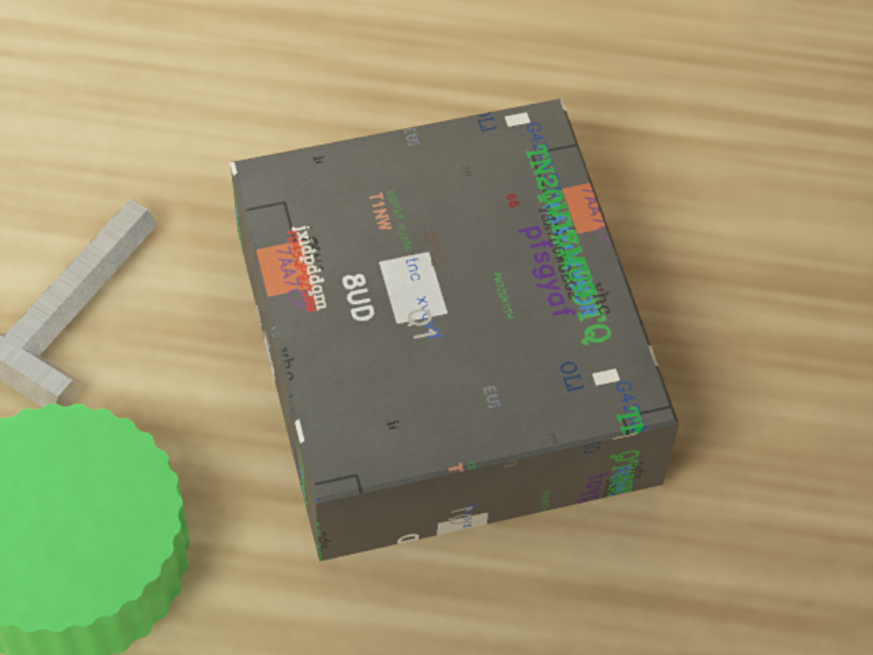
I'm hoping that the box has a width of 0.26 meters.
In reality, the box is 0.08 meters wide.
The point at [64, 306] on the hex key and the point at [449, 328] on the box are 0.09 meters apart.
